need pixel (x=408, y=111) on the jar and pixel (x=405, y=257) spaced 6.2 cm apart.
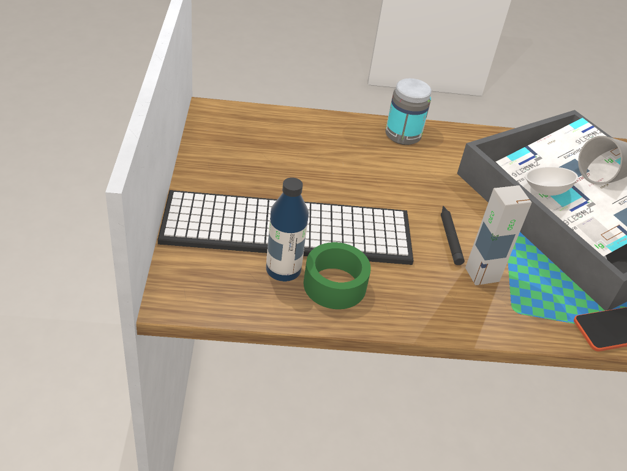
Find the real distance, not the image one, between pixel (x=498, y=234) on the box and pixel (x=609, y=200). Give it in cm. 30.5 cm
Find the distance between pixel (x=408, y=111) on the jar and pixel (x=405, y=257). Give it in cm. 34.8 cm
